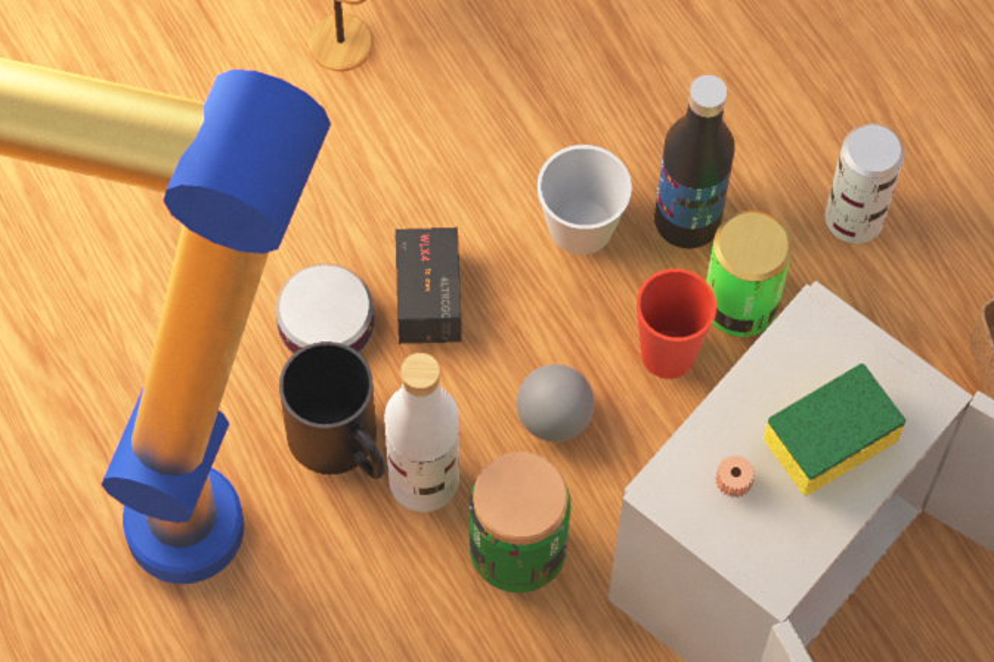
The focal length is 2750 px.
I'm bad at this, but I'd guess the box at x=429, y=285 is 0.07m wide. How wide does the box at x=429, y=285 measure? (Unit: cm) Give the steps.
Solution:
Distance ~ 237.9 cm
Opposite edges: (398, 286), (460, 284)
Span in pixels = sqrt((460 - 398)**2 + (286 - 284)**2) = 62 px
Real span = distance * span in pixels / focal length = 237.9 * 62 / 2750 = 5.4 cm
